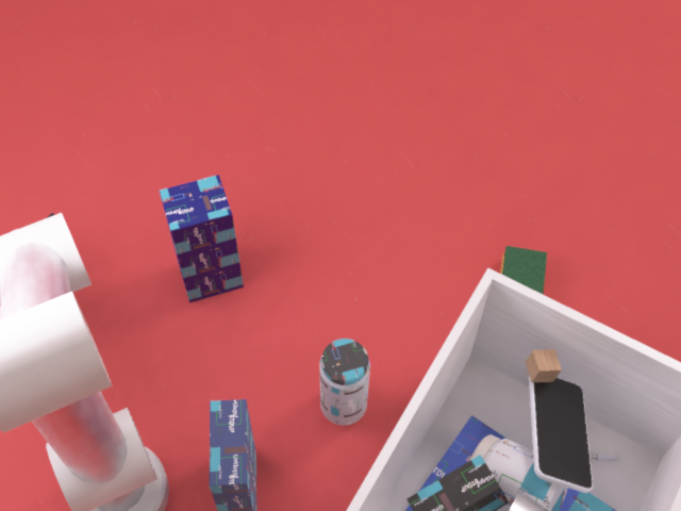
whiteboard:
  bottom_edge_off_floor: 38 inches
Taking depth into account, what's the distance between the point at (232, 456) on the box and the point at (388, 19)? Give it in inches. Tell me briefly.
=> Estimated: 33.6 inches.
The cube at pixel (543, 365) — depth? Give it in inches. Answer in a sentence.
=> The depth is 45.6 inches.
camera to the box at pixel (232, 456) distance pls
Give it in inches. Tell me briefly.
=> Depth: 43.4 inches.
